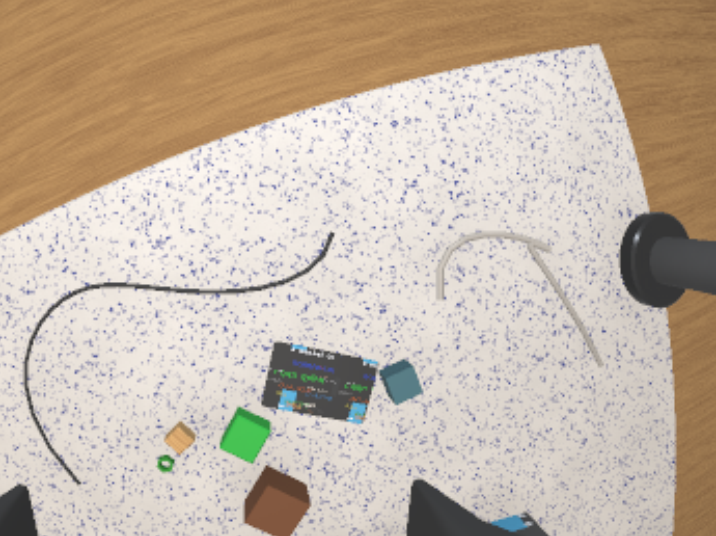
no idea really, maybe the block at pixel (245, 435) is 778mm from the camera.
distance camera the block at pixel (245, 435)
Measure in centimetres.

approximately 37.2 centimetres

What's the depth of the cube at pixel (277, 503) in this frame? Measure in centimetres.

approximately 36.5 centimetres

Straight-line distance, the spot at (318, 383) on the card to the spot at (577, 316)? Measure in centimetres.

approximately 24 centimetres

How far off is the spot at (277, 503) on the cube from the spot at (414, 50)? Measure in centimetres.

approximately 114 centimetres

